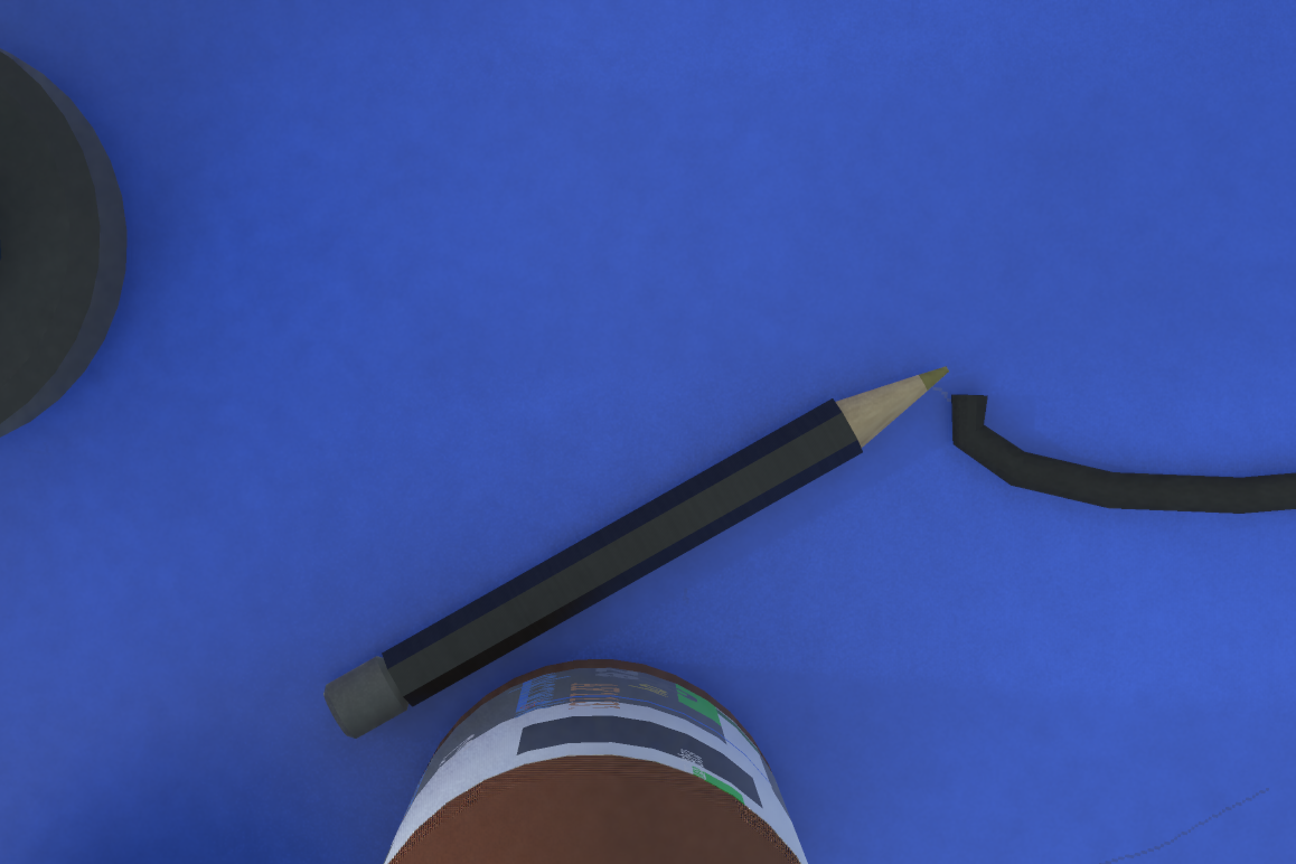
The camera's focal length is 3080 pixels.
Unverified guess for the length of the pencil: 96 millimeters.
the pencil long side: 115 millimeters.
